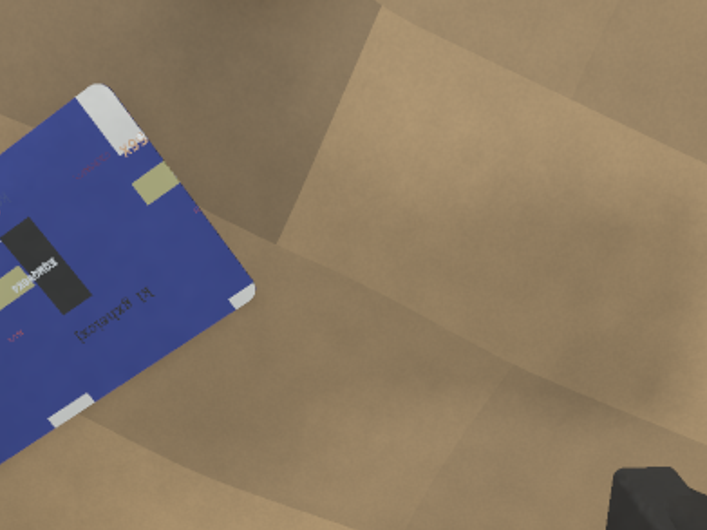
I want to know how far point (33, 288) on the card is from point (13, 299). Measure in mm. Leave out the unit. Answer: 5
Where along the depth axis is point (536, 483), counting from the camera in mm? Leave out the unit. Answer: 178
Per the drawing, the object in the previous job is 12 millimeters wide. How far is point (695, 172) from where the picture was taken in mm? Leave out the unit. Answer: 158
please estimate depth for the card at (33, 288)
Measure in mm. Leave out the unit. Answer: 159
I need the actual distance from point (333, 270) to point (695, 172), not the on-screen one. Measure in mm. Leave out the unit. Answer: 76
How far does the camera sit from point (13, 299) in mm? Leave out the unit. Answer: 160
